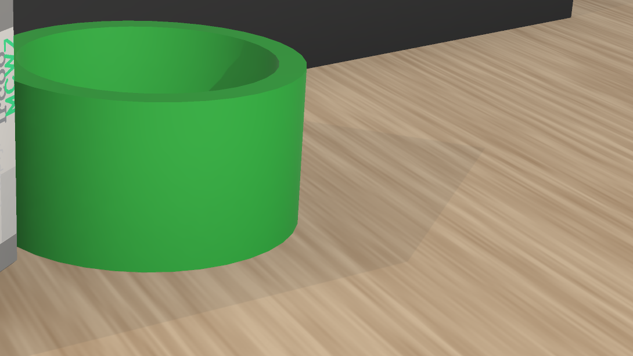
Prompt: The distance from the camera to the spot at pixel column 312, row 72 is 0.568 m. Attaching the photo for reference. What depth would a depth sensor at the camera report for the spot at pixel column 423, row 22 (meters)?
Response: 0.62 m

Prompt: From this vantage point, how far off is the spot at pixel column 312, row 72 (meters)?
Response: 0.568 m

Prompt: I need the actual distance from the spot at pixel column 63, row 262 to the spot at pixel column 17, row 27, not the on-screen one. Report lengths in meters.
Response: 0.131 m

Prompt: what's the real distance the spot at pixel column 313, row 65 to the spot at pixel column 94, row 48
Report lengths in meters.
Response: 0.171 m

